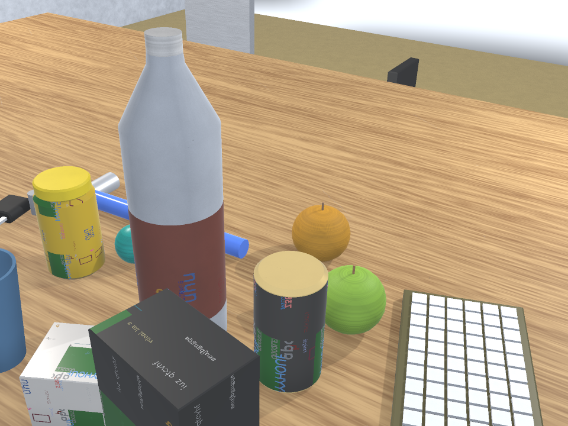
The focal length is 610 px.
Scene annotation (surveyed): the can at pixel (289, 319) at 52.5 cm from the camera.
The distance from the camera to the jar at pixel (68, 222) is 67.3 cm.
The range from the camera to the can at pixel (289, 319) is 52.5 cm.
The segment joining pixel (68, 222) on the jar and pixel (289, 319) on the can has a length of 29.4 cm.
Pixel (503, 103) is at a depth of 370.6 cm.
